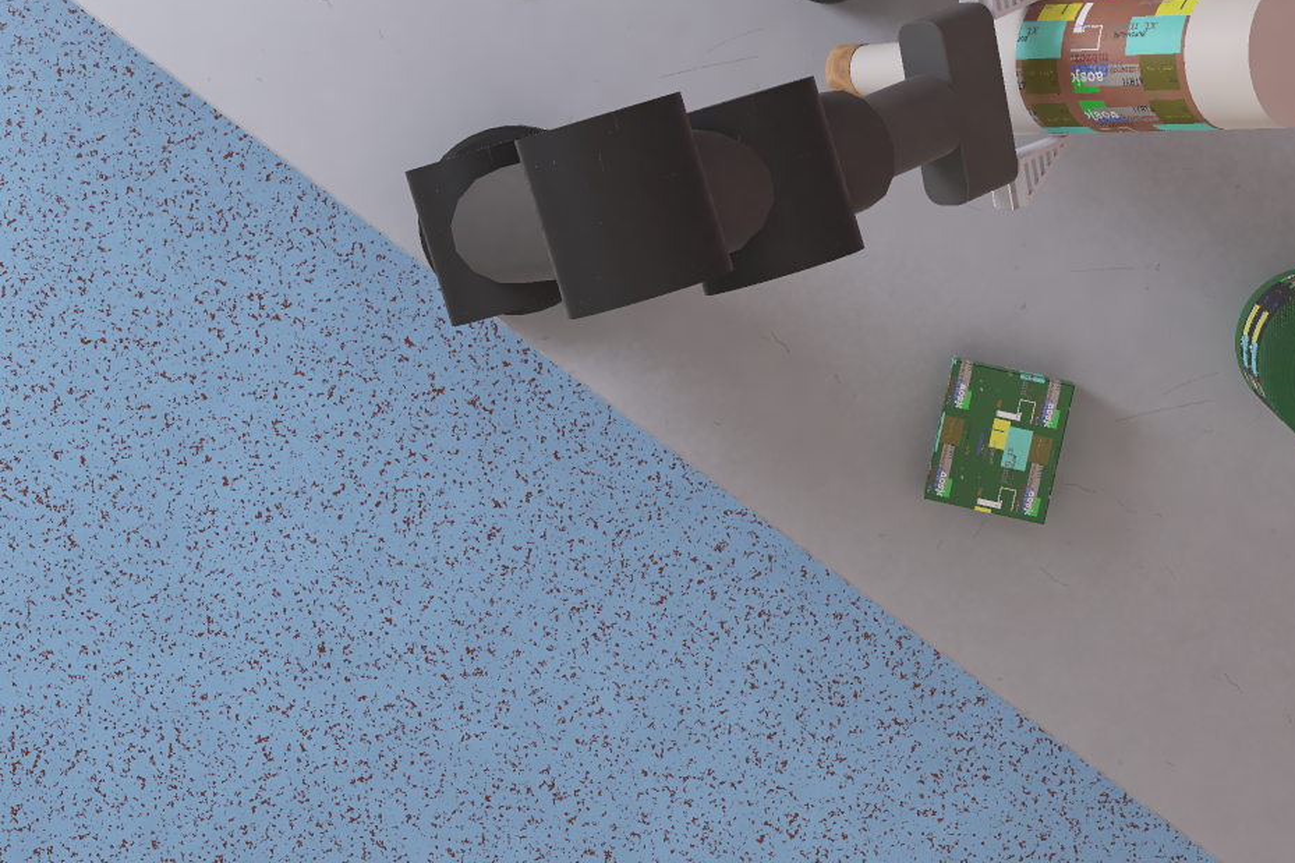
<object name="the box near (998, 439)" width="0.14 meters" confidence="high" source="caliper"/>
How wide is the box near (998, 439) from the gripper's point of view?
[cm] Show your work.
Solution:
Real size ≈ 14.0 cm (from the question)
So the width is 14.0 cm.
